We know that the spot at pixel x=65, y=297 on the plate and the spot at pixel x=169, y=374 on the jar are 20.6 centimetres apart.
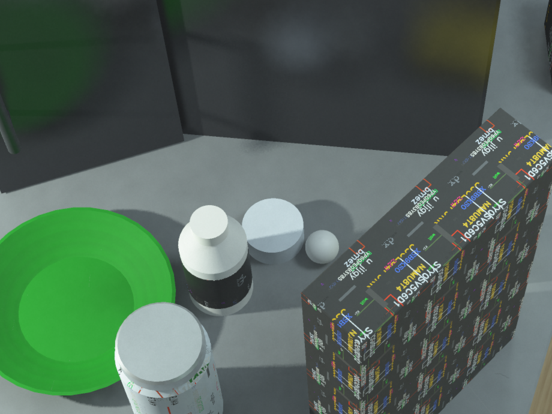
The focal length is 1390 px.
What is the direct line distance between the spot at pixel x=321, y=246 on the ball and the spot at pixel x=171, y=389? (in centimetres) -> 21
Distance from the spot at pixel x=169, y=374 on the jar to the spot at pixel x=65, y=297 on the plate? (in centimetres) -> 20.6
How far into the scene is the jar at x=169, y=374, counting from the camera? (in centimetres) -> 96
